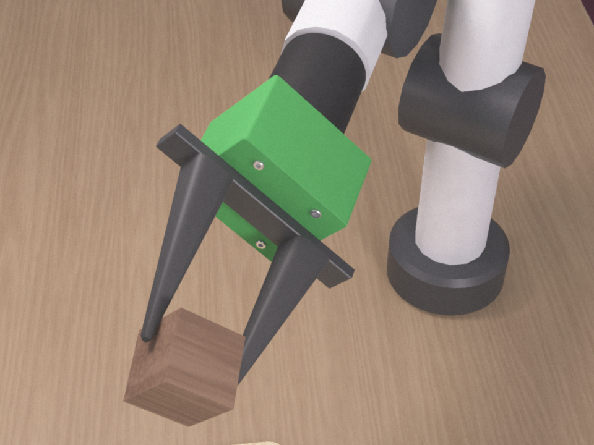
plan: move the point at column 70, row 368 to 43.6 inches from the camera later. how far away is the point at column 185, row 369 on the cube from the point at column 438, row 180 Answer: 11.7 inches
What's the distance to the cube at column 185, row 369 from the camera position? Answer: 15.7 inches
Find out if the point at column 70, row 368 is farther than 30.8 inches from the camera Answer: no
